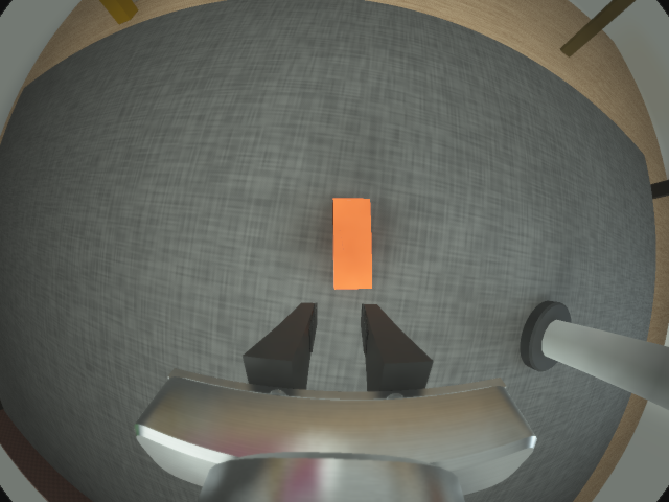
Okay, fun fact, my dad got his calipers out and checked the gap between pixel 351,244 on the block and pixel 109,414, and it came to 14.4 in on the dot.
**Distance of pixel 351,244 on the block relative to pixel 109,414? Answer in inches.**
The vector from pixel 351,244 on the block to pixel 109,414 has a length of 14.4 in.

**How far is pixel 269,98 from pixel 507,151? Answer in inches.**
The vector from pixel 269,98 to pixel 507,151 has a length of 9.8 in.

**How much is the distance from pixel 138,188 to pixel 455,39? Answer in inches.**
From pixel 138,188 to pixel 455,39 it is 16.1 in.

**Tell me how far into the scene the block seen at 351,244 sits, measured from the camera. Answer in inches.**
The block seen at 351,244 has a depth from the camera of 7.1 in.

